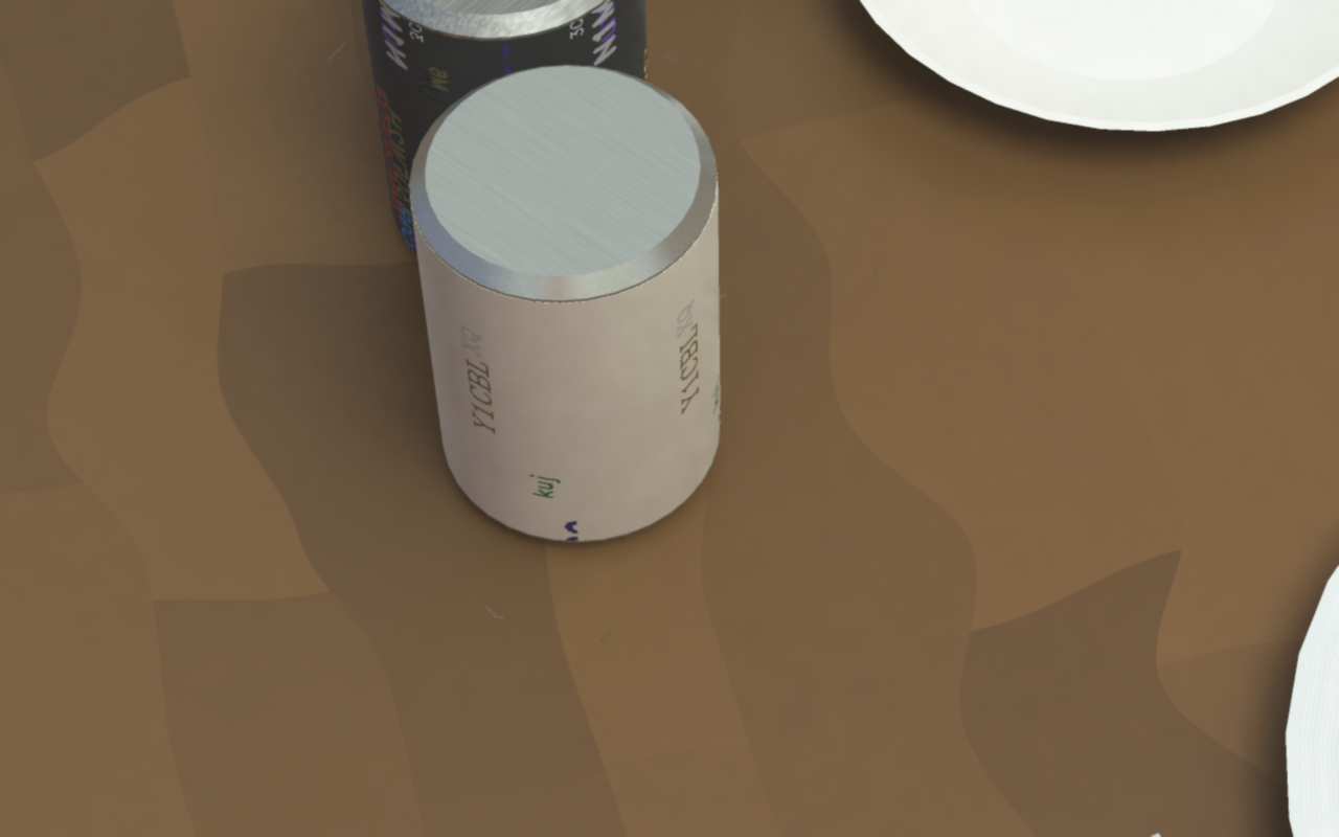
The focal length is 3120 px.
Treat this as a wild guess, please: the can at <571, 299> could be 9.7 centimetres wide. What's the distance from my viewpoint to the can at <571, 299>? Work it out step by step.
Real span ≈ 7.2 cm
Edges: (425, 308), (717, 299)
Span in the image = sqrt((717 - 425)^2 + (308 - 299)^2) = 292 px
Depth = focal length * real span / span in the image = 3120 * 7.2 / 292 = 76.9 cm
